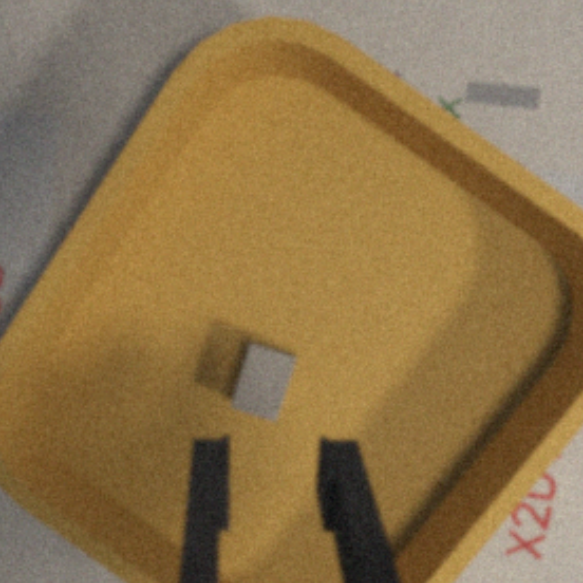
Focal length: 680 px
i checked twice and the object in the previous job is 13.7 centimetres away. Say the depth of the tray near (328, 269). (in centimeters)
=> ~27.9 centimetres
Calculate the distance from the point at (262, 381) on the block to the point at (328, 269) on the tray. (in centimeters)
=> ~5.3 centimetres
